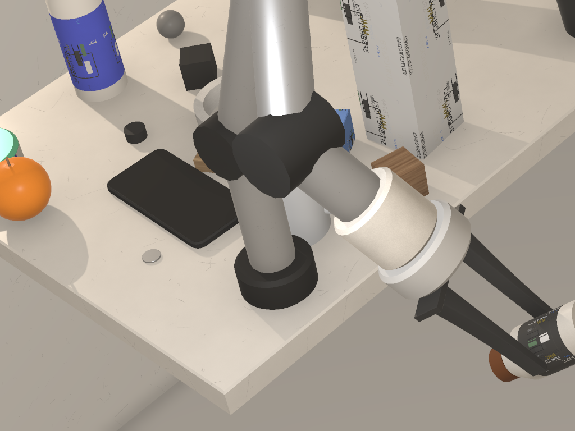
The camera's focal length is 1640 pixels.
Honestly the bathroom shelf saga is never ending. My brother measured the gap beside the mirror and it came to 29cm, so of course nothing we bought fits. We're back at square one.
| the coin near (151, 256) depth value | 156.4cm |
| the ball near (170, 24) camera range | 182.7cm |
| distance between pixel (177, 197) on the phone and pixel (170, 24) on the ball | 28.9cm |
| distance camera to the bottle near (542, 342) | 124.1cm |
